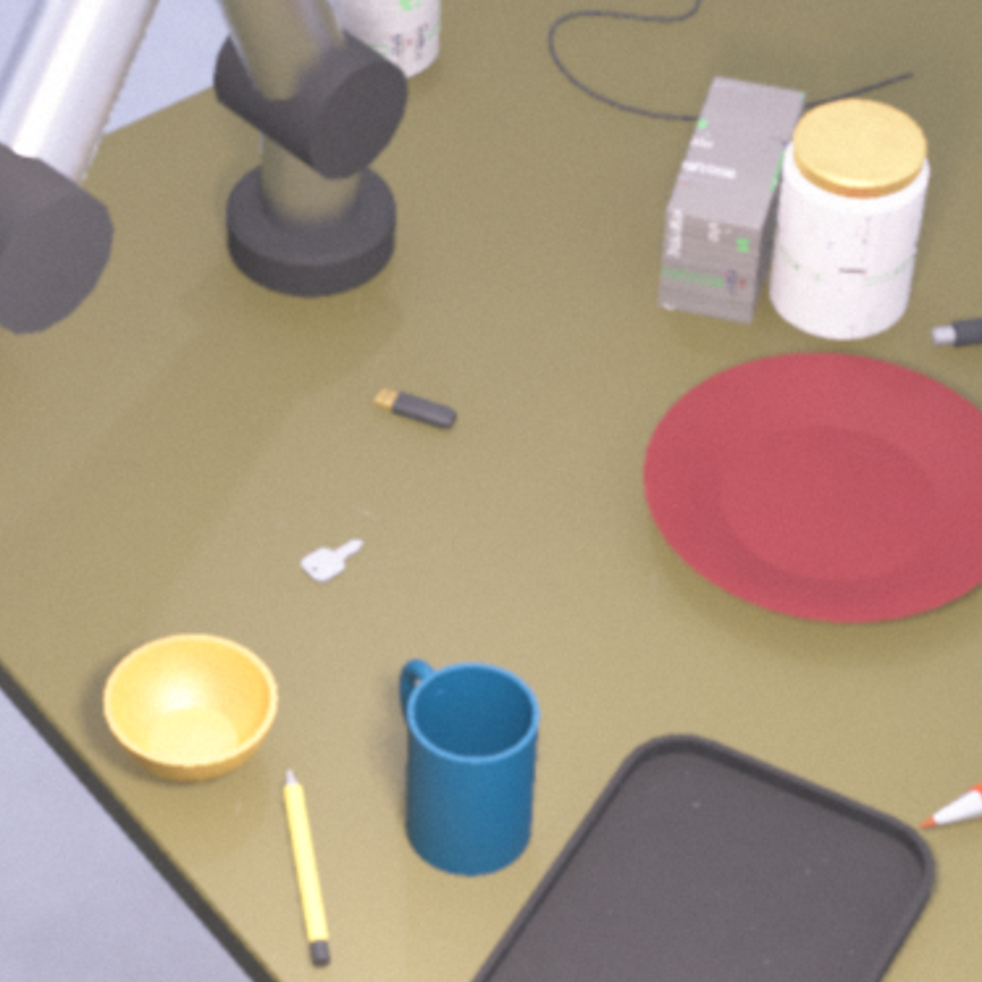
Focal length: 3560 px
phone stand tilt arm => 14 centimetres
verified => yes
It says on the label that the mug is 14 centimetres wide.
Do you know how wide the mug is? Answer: 14 centimetres
